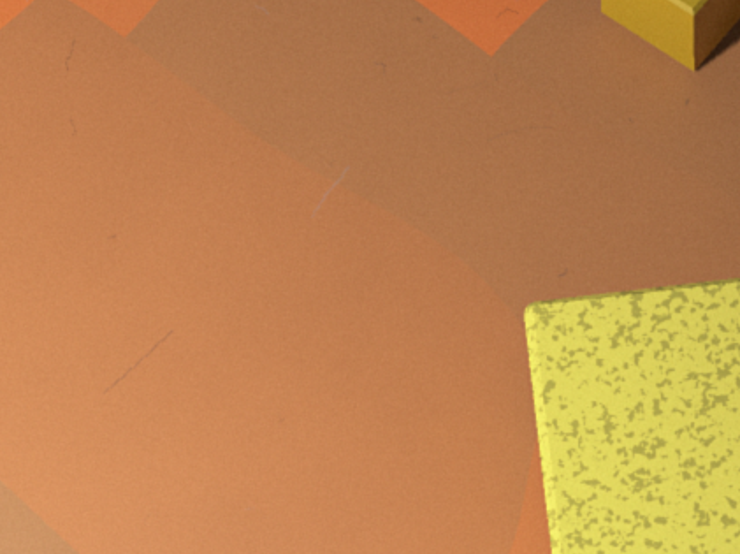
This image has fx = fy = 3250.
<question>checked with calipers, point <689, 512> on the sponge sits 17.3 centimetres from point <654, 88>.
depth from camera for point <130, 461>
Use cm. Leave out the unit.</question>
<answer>101.3</answer>
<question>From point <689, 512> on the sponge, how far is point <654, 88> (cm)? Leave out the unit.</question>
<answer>17.3</answer>
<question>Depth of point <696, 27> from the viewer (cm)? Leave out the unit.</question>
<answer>103.2</answer>
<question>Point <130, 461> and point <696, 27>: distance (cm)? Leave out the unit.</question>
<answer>22.5</answer>
